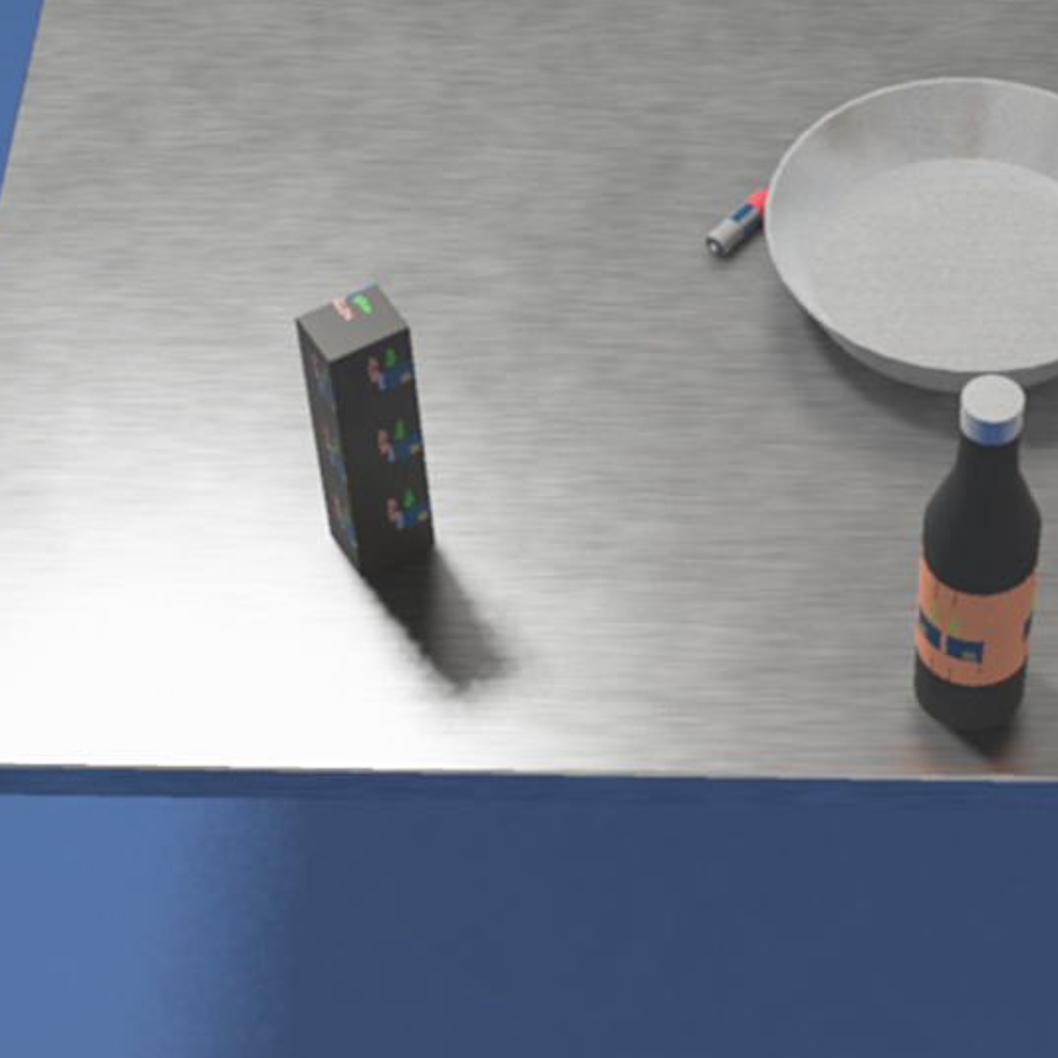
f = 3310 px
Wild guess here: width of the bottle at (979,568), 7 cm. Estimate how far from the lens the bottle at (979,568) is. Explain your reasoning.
Physical size ≈ 5.8 cm
Opposite edges: (921, 548), (1036, 557)
Apparent size = √((1036 − 921)² + (557 − 548)²) = 115 px
Depth = focal length × physical size / apparent size = 3310 × 5.8 / 115 = 166.9 cm
